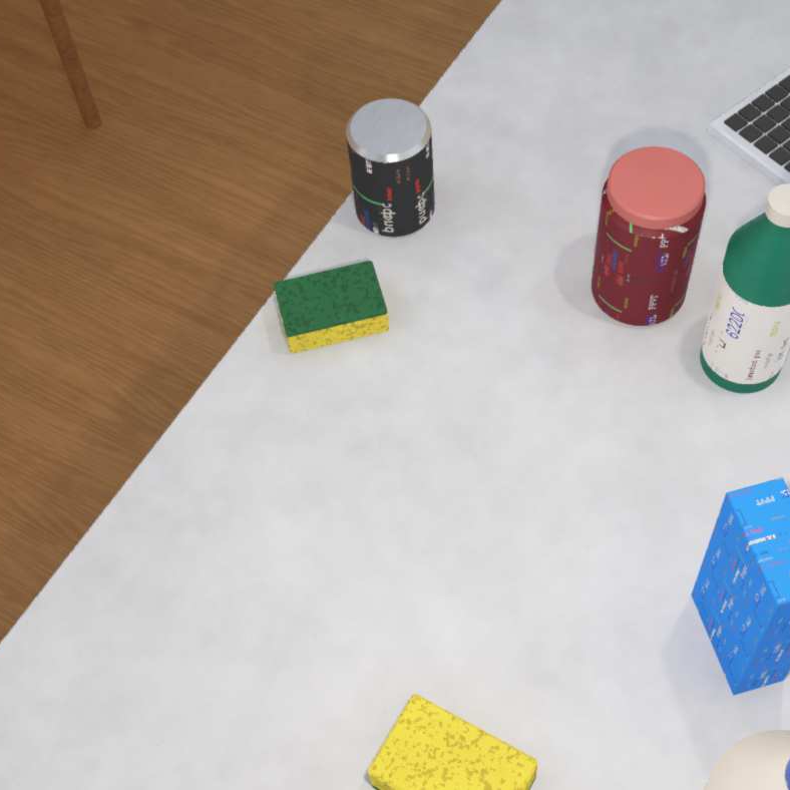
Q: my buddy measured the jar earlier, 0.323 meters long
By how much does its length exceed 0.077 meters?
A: 0.246 meters
